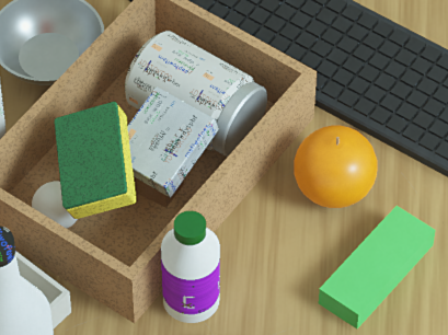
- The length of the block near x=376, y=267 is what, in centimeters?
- 13 cm
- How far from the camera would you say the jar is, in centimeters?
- 216 cm
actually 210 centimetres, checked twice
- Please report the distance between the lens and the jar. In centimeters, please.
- 210 cm
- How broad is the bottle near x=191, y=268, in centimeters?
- 5 cm
